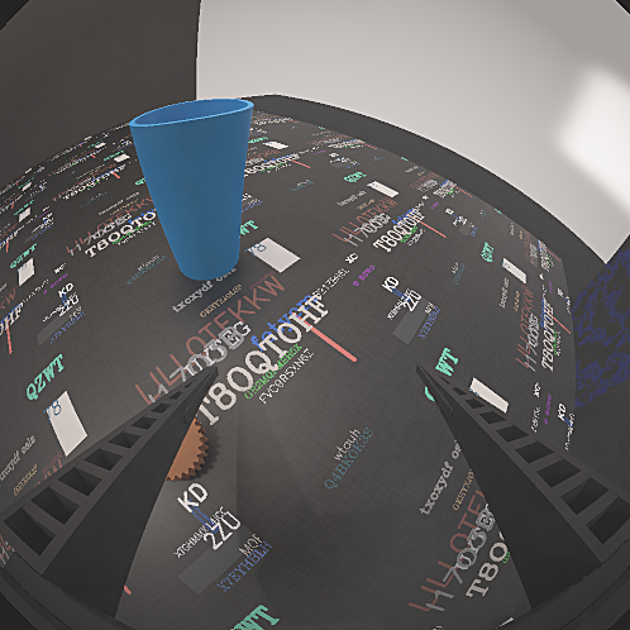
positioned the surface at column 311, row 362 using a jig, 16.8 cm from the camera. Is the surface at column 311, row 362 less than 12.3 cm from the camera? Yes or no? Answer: No.
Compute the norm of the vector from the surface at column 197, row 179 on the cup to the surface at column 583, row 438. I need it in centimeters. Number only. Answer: 186.9
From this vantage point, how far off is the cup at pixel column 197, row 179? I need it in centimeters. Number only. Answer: 12.3
